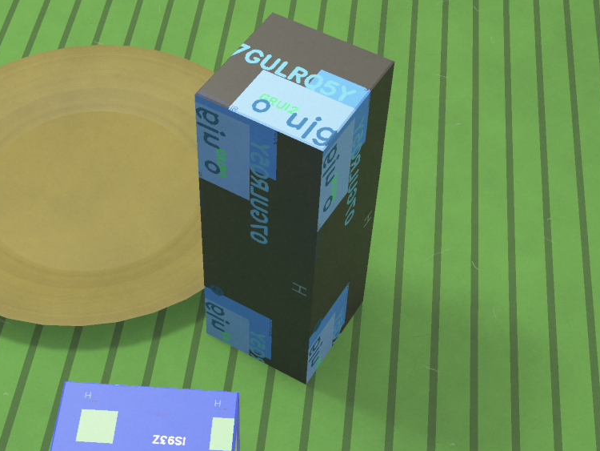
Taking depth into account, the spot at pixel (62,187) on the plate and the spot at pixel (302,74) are 0.27 meters apart.
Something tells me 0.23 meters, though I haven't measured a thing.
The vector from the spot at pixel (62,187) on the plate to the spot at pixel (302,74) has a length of 0.27 meters.
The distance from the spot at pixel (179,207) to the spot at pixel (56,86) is 0.14 meters.
